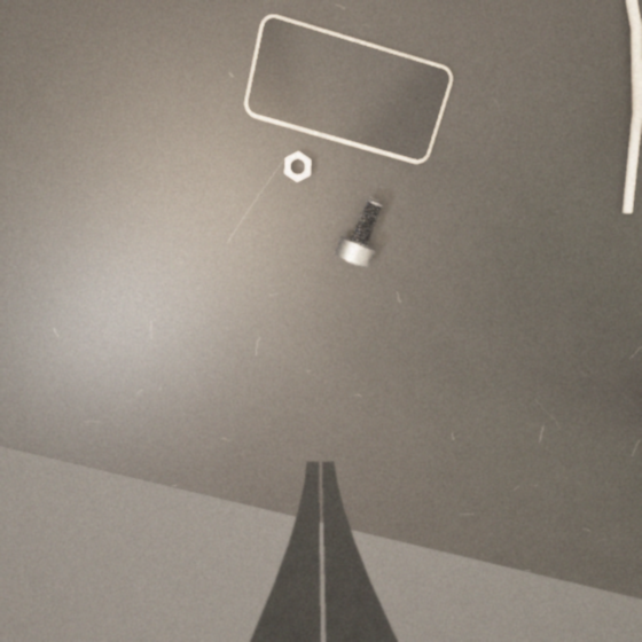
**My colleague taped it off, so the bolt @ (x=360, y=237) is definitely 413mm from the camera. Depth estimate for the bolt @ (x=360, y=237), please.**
413mm

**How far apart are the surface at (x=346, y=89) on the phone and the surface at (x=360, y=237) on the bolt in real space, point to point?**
118mm

